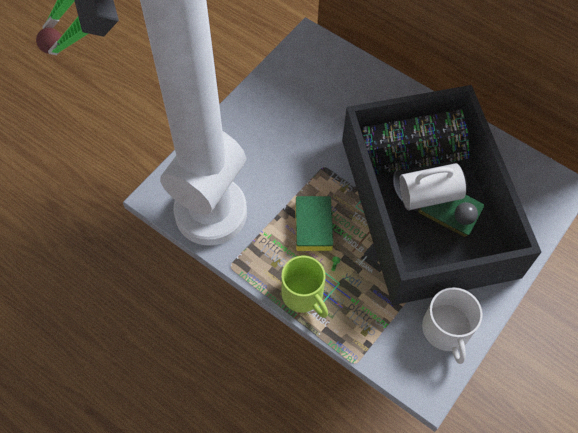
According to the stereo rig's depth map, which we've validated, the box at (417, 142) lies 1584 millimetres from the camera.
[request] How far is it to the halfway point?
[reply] 792 millimetres
